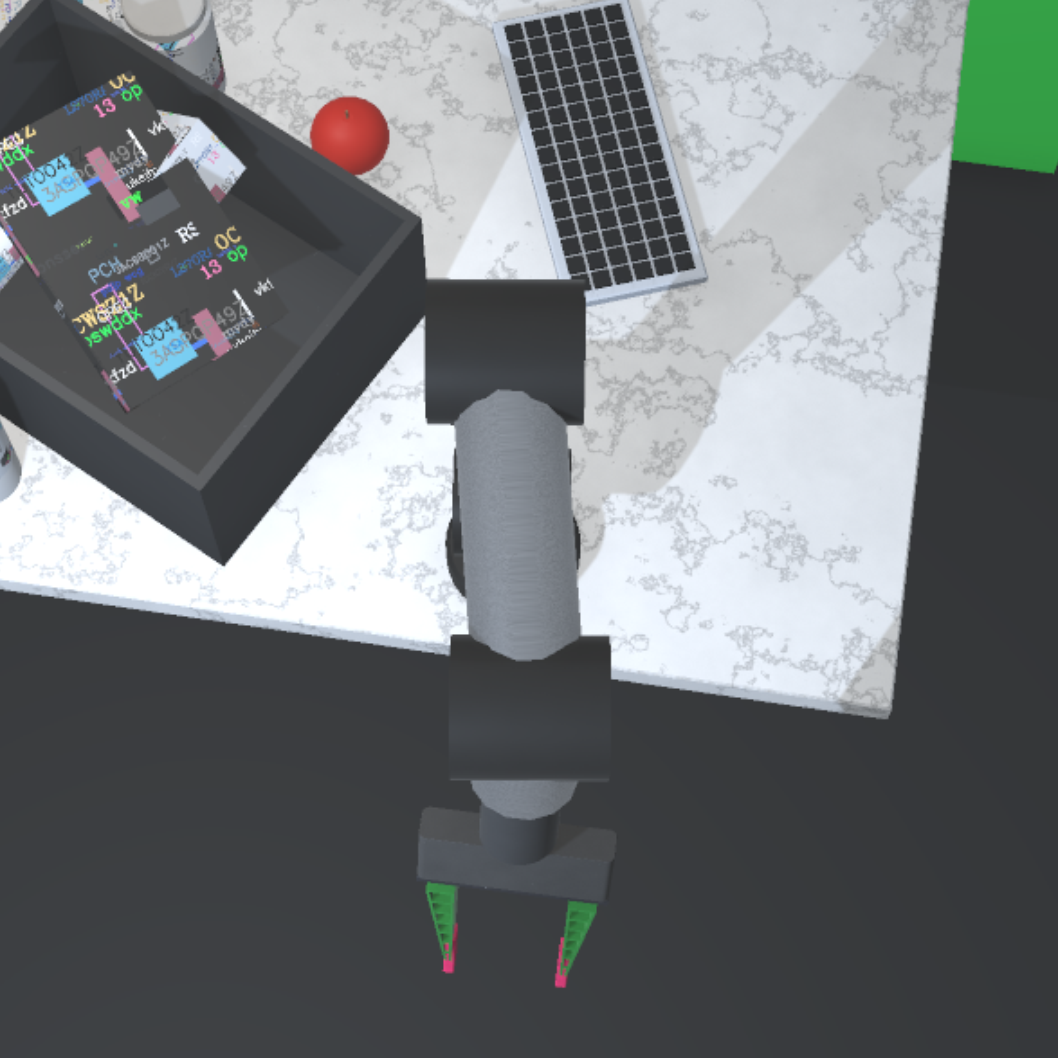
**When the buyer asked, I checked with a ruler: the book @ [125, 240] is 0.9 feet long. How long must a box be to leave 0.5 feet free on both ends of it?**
1.9 feet

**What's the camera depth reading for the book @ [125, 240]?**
7.8 feet

